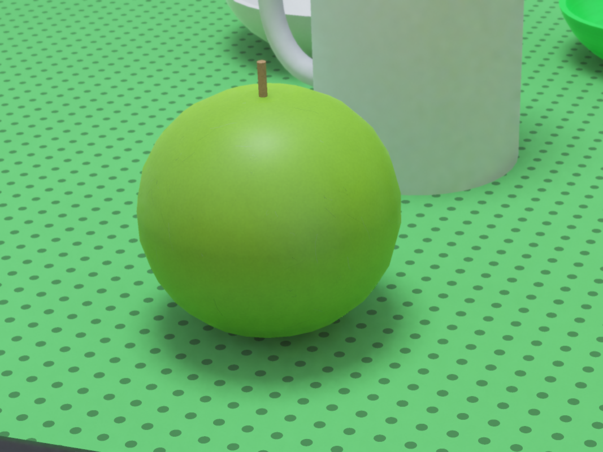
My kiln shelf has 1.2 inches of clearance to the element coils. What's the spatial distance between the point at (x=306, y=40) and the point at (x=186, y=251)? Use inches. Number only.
9.5
